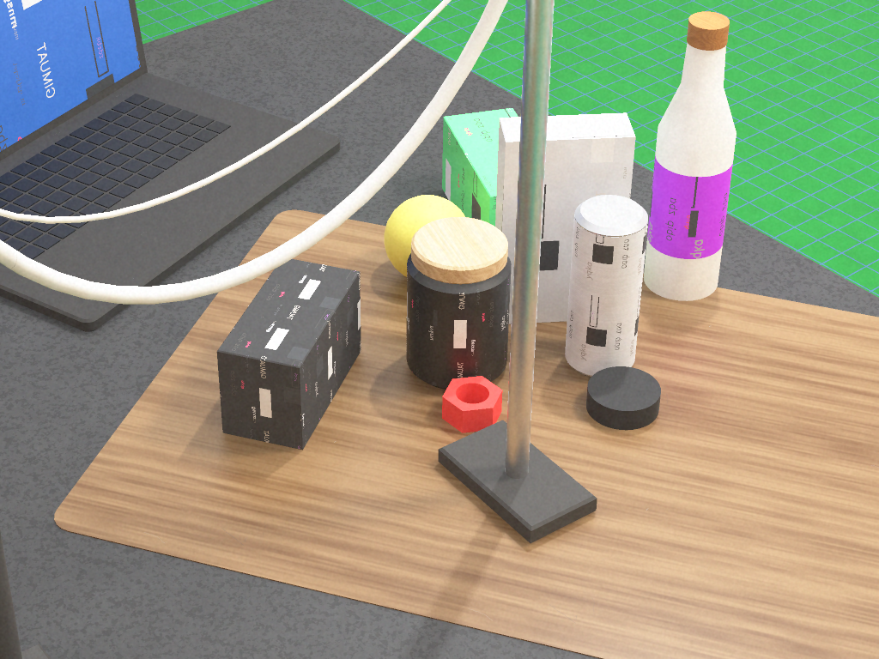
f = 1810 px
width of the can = 0.05 metres
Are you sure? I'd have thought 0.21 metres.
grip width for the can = 0.05 metres
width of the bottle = 0.06 metres
